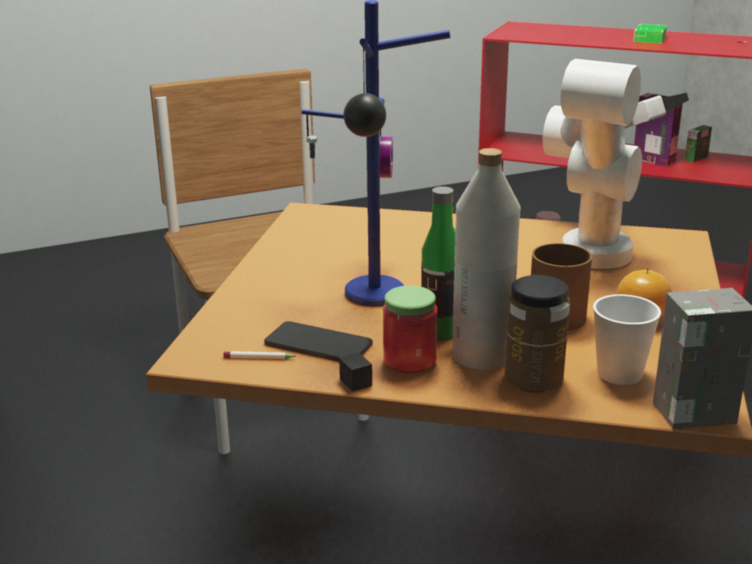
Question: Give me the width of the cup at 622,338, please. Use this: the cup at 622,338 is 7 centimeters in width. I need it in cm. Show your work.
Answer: True size ~ 7.0 cm (as stated)
Answer: 7.0 cm
